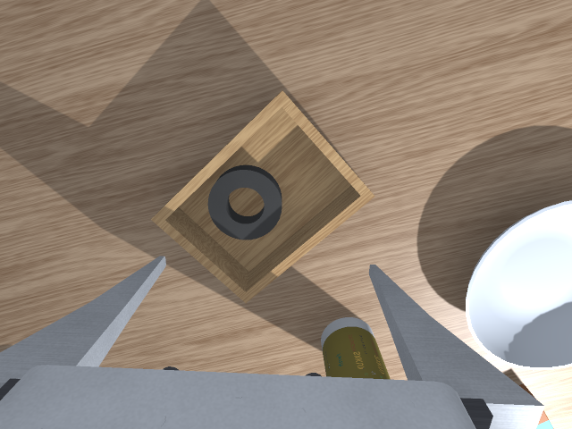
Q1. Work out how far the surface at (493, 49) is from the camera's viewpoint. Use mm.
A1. around 278 millimeters

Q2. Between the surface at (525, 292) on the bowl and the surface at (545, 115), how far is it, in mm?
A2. around 169 millimeters

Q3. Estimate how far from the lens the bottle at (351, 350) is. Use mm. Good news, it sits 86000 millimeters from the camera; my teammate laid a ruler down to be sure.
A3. 86000 millimeters can't be right. It looks like about 315 millimeters.

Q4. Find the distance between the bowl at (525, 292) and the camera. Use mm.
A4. around 348 millimeters

